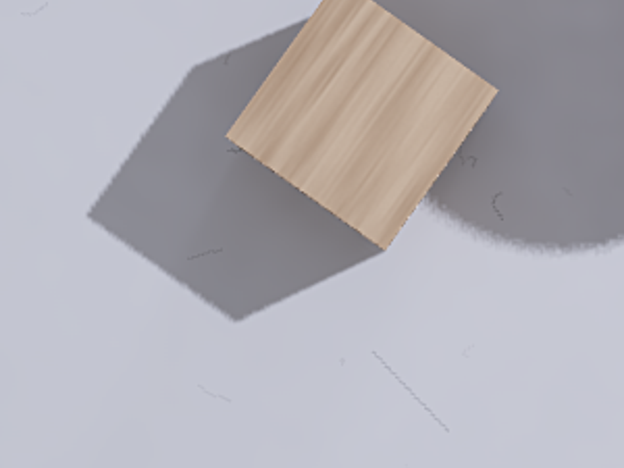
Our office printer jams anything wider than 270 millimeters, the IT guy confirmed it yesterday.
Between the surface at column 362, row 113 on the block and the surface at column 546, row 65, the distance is 56 millimeters.
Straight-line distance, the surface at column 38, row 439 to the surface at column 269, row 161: 86 millimeters.
